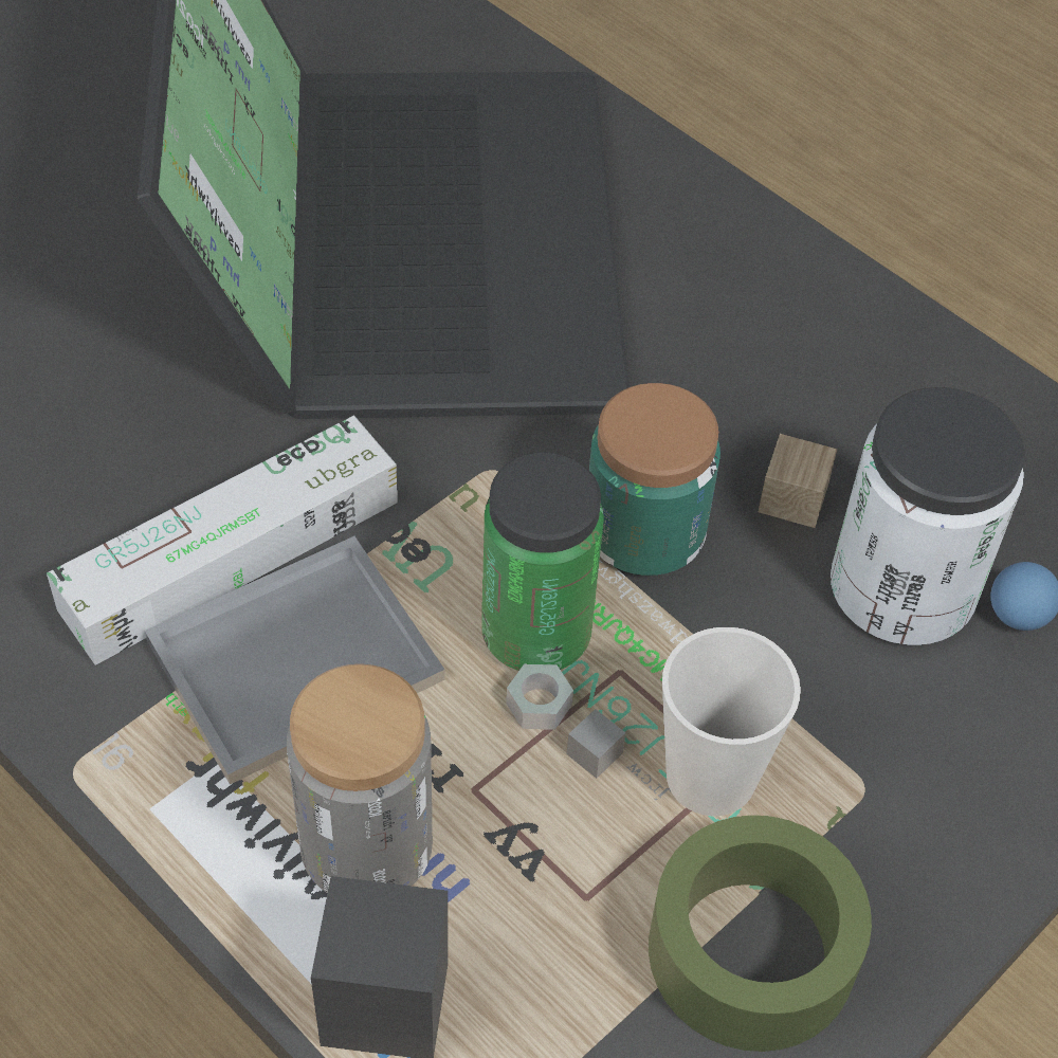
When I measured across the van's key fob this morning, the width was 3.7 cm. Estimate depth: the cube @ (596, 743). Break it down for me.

Physical size ~ 3.0 cm
Edges: (576, 762), (614, 725)
Apparent size = sqrt((614 - 576)**2 + (762 - 725)**2) = 53 px
Focal length ~ 1920 px
Distance from the camera = focal length * physical size / apparent size = 1920 * 3.0 / 53 = 108.7 cm
